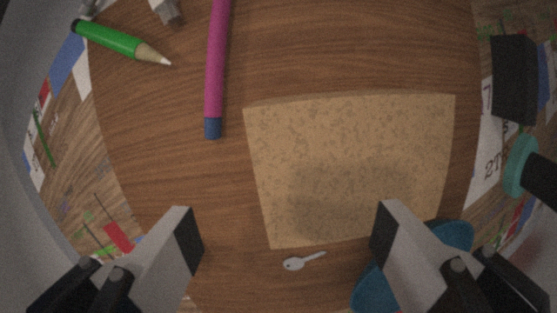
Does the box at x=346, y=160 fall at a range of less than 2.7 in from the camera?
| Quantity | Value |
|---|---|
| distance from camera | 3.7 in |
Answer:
No.
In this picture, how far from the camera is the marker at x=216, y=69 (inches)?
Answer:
4.6 in.
